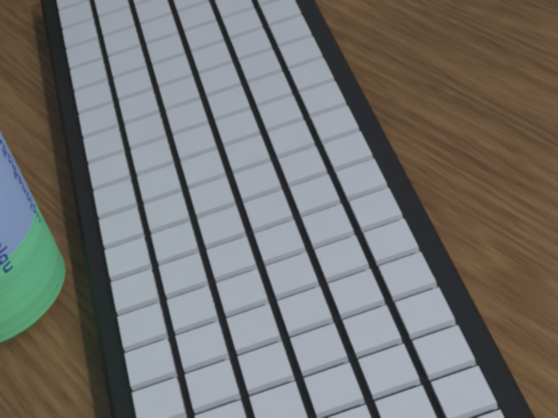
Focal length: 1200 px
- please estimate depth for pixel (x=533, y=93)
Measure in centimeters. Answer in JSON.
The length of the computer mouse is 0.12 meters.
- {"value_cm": 50.5}
